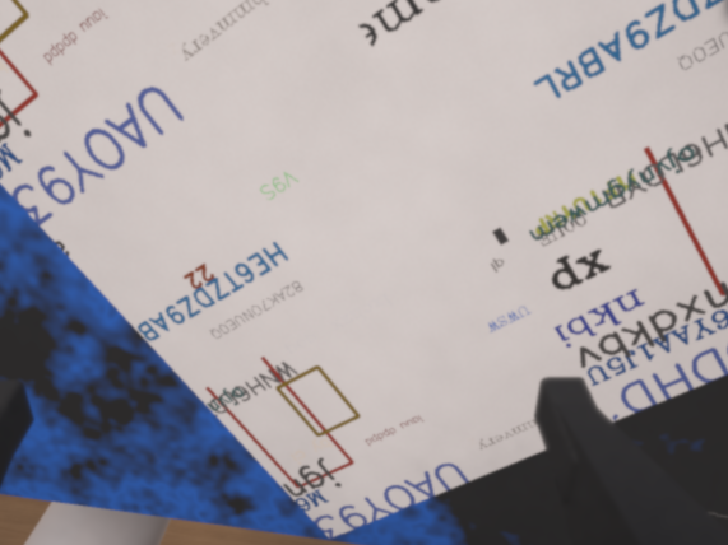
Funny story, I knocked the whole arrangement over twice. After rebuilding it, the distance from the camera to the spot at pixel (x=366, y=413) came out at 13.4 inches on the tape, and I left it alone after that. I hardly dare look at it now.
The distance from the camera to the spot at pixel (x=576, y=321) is 12 inches.
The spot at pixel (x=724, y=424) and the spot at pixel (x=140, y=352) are 11.2 inches apart.
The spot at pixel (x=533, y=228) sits 11.3 inches from the camera.
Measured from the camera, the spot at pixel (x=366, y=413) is 13.4 inches away.
